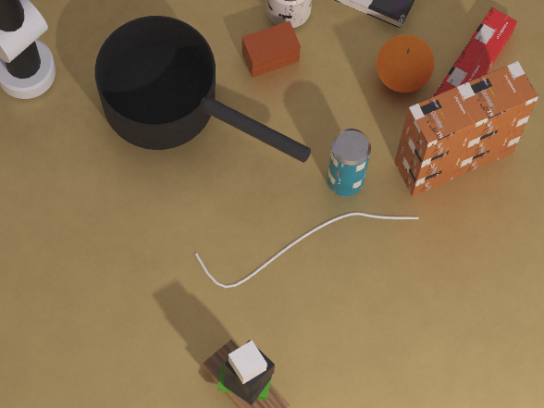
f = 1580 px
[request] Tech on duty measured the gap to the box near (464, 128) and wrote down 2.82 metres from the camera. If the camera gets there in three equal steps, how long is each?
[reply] Going by the figure you gave, it's 0.94 metres.
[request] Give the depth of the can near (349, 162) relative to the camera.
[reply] 2.9 metres from the camera.
